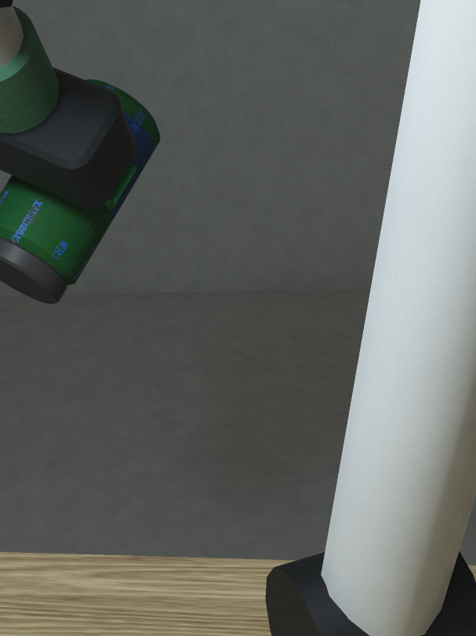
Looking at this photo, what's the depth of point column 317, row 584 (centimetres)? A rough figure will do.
35
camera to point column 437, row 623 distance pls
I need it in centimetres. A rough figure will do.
35
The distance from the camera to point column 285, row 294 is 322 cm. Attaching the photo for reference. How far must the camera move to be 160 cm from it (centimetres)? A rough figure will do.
162
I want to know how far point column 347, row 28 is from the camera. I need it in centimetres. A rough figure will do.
291
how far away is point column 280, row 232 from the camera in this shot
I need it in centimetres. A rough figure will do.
317
